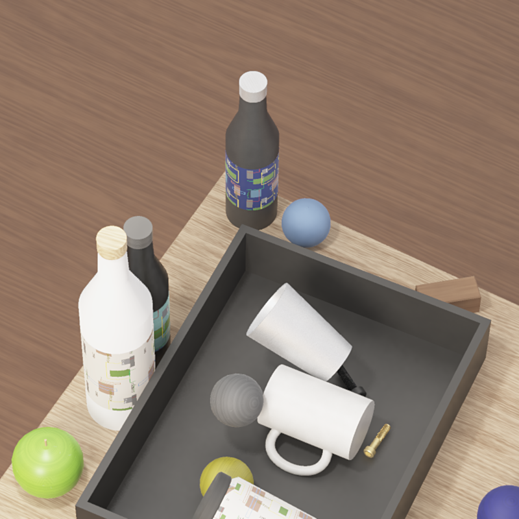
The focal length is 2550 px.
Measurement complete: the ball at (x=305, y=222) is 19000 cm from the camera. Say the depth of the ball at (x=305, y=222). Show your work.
19000 cm can't be right, so I'll go by the picture.
Physical span ≈ 5.5 cm
Endpoints: (281, 223), (330, 223)
Apparent span = 330 - 281 = 49 px
Depth = focal length · physical span / apparent span = 2550 · 5.5 / 49 = 286.2 cm
